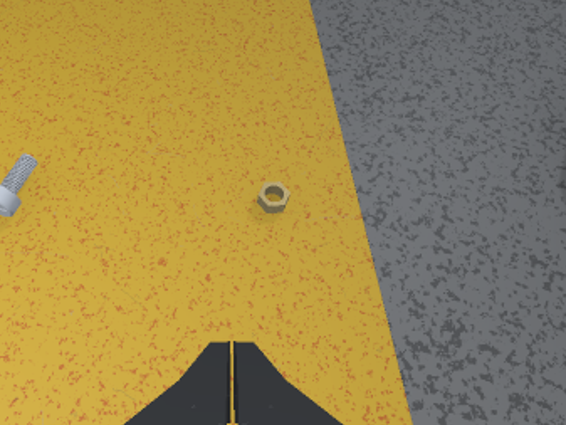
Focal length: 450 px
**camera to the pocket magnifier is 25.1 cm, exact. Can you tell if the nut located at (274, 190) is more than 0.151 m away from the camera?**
Yes.

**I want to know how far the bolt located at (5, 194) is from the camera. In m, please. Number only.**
0.177

